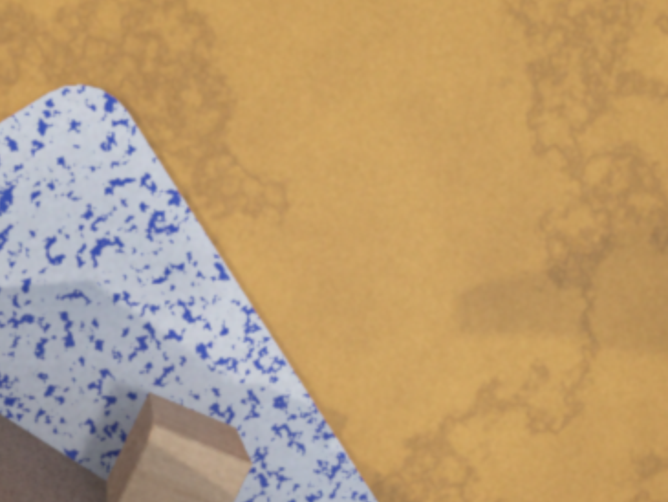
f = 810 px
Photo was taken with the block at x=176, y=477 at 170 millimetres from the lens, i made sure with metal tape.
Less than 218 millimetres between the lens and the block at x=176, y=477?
Yep.
